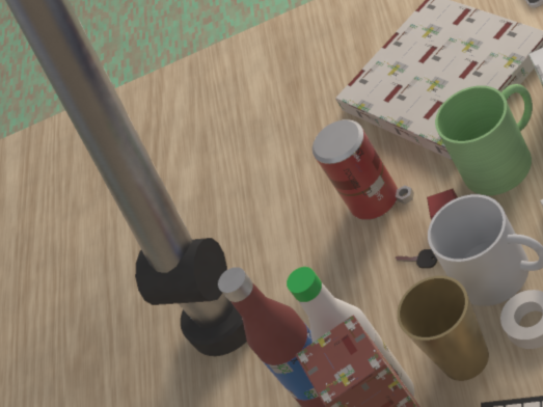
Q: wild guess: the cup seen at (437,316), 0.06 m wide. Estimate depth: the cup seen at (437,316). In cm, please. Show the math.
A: Physical span ~ 7.0 cm
Edges: (423, 352), (470, 305)
Span in pixels = sqrt((470 - 423)**2 + (352 - 305)**2) = 66 px
Focal length ~ 1200 px
Depth = focal length * physical span / span in pixels = 1200 * 7.0 / 66 = 127.3 cm
